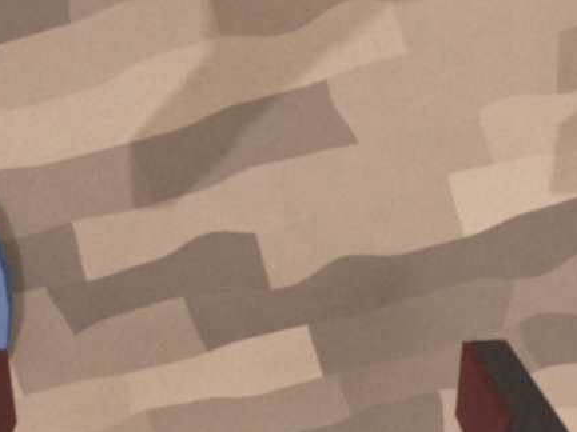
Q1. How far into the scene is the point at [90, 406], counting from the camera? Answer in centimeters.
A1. Roughly 16.8 cm from the viewpoint.

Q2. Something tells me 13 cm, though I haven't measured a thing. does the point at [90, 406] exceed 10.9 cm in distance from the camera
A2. yes

